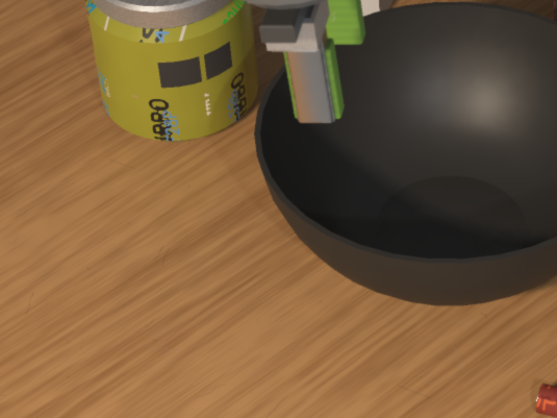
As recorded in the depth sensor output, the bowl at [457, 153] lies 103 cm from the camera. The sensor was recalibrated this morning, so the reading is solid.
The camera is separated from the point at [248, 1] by 53.9 cm.
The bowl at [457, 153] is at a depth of 103 cm.
